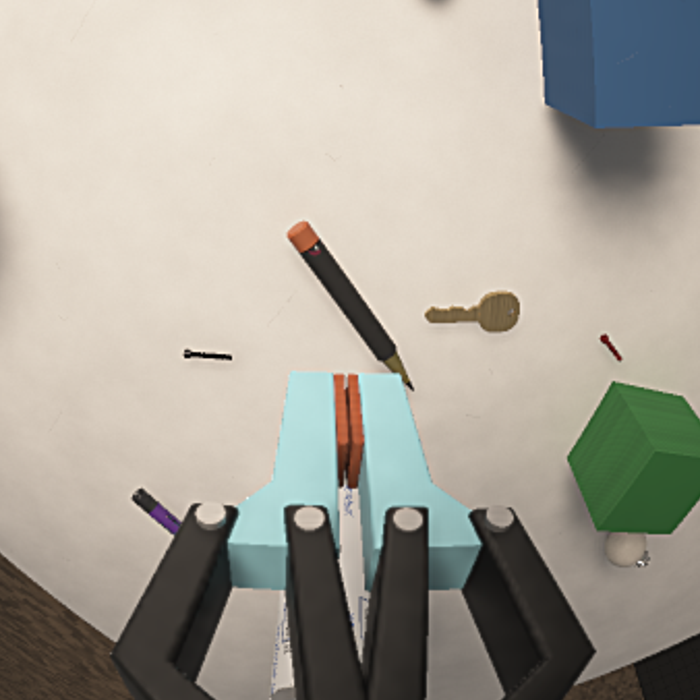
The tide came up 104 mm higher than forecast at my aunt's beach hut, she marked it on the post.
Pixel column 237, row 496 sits 336 mm from the camera.
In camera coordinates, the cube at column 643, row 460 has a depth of 257 mm.
